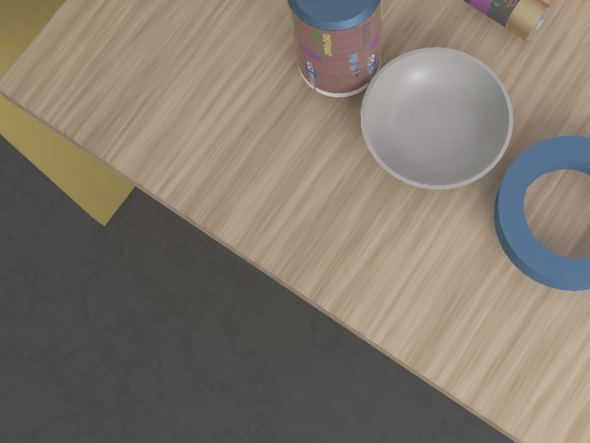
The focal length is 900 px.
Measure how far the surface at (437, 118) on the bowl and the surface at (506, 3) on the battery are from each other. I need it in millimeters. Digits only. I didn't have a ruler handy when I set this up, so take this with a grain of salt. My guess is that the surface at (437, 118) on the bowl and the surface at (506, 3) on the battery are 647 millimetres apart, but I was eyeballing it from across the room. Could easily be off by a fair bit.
104
